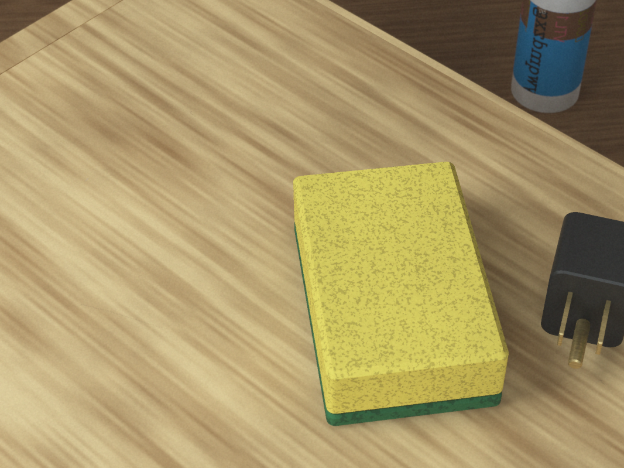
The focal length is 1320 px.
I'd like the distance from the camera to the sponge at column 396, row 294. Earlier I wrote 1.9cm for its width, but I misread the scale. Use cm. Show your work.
Real span ~ 6.0 cm
Endpoints: (307, 306), (486, 276)
Apparent span = sqrt((486 - 307)**2 + (306 - 276)**2) = 181 px
Depth = focal length * real span / apparent span = 1320 * 6.0 / 181 = 43.8 cm
